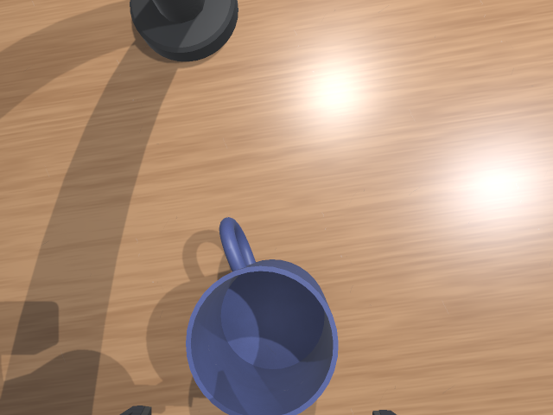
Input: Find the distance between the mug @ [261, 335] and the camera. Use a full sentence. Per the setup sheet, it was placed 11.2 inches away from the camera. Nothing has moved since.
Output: The range from the camera to the mug @ [261, 335] is 11.2 inches.
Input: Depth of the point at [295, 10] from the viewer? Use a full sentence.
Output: The distance between the lens and the point at [295, 10] is 12.1 inches.
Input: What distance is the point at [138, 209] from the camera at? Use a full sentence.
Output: Seen from the camera, the point at [138, 209] lies at a depth of 11.9 inches.
